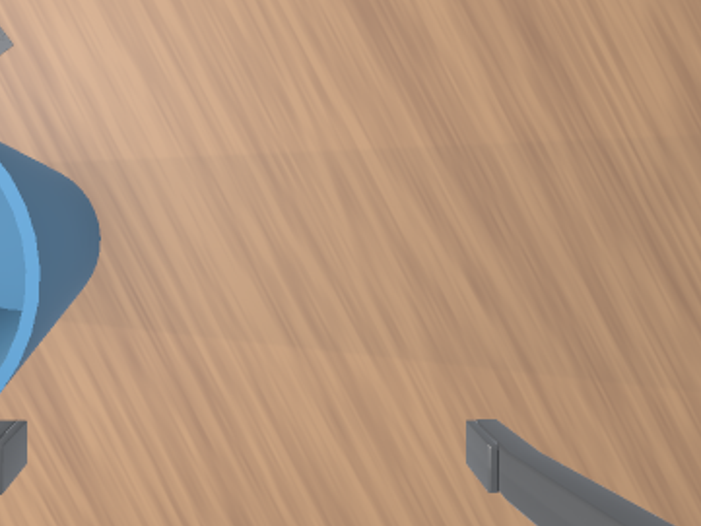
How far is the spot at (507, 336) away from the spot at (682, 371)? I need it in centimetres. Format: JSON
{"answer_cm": 6.8}
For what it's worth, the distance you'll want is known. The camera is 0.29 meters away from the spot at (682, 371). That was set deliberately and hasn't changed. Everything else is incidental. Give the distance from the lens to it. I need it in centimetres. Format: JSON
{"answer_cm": 29}
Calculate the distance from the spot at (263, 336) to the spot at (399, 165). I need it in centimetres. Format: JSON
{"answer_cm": 8.3}
